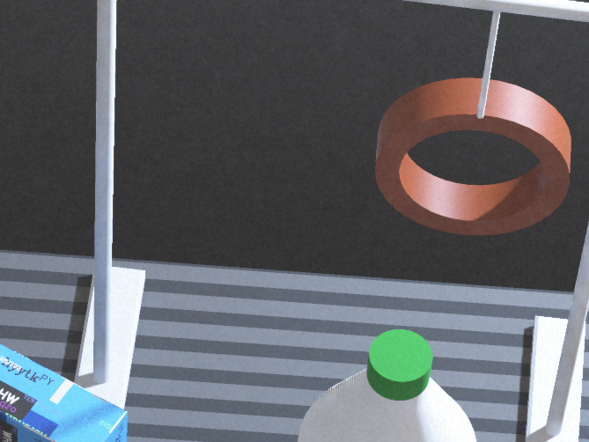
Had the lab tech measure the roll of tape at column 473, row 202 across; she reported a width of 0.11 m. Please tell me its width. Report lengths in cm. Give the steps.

Physical size = 11.0 cm (as stated)
There's nothing to calculate: the width is 11.0 cm.
